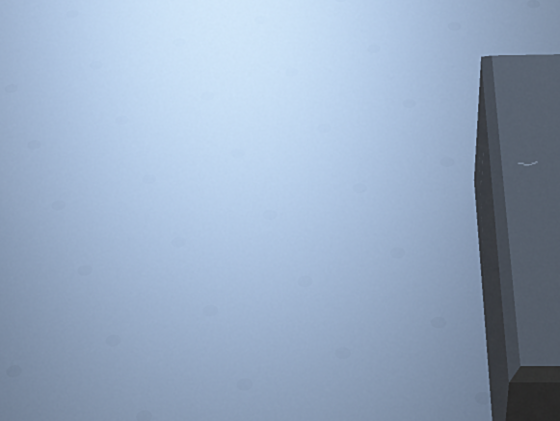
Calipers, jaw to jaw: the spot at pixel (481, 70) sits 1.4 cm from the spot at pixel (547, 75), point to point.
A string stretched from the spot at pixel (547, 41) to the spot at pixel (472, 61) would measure 1.9 cm.
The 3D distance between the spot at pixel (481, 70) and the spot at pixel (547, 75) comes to 1.4 cm.
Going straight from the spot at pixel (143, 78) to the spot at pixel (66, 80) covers 1.8 cm.
